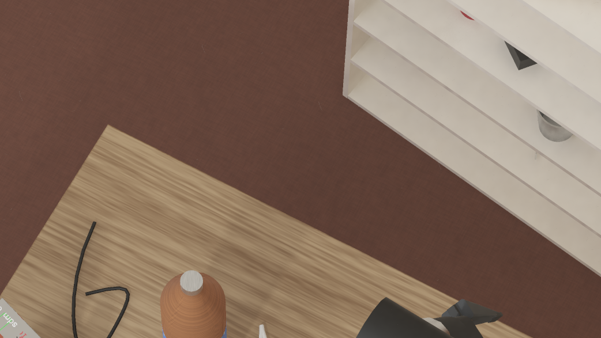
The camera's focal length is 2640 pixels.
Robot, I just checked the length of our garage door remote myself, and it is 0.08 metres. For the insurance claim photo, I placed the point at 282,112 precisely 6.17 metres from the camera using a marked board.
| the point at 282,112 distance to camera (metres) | 6.17 |
